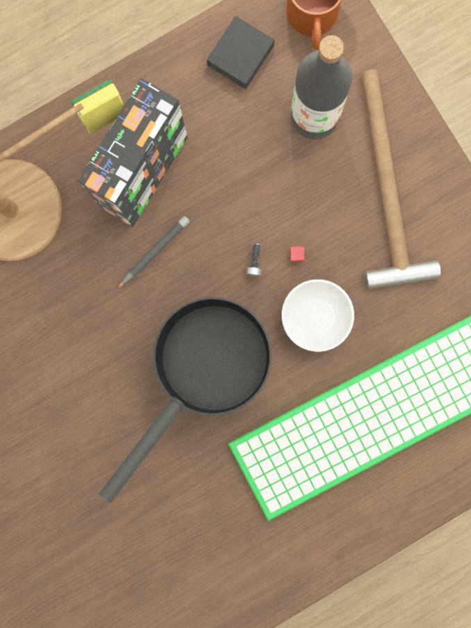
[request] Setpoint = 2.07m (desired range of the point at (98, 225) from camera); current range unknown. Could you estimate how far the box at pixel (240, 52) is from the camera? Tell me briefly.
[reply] The depth at the box at pixel (240, 52) is 1.47m.
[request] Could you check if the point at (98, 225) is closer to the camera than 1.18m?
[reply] no
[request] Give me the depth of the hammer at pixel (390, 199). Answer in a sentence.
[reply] The distance from the camera to the hammer at pixel (390, 199) is 1.46m.
